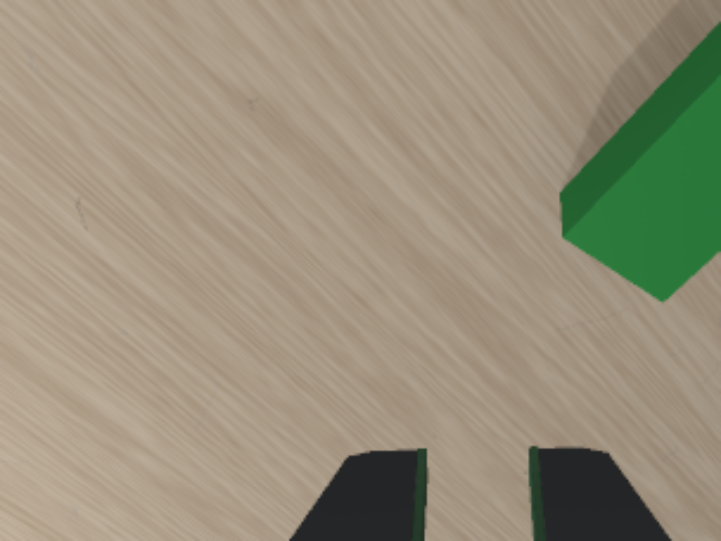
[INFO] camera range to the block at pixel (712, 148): 17 centimetres
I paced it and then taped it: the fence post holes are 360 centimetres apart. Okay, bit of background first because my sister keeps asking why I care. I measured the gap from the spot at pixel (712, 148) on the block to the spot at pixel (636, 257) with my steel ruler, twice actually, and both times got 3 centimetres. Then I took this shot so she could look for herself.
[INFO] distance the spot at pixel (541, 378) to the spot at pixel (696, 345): 4 centimetres
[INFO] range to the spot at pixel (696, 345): 22 centimetres
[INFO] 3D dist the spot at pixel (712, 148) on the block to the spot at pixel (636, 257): 3 centimetres
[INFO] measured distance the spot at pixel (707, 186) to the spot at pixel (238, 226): 11 centimetres
